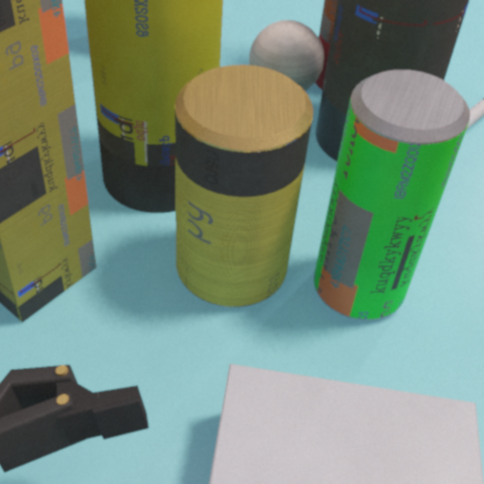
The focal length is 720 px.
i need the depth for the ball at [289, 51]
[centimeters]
~50.9cm

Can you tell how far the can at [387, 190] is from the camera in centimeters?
~33.2cm

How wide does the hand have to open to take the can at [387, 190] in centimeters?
~5.2cm

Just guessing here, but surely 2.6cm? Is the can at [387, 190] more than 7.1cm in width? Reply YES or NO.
NO

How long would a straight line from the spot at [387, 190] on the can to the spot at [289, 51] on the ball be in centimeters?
~20.9cm

